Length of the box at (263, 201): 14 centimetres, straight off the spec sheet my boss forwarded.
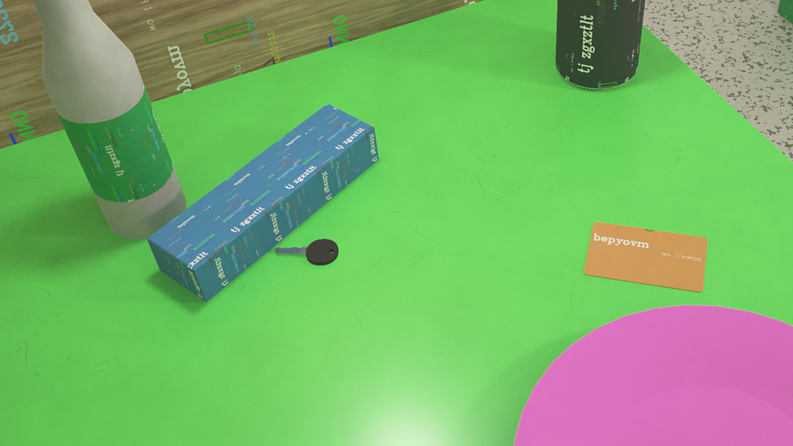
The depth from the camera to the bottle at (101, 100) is 46 centimetres.
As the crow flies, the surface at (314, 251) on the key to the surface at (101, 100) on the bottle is 13 centimetres.
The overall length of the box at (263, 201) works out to 14 centimetres.
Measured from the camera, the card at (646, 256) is 51 centimetres away.
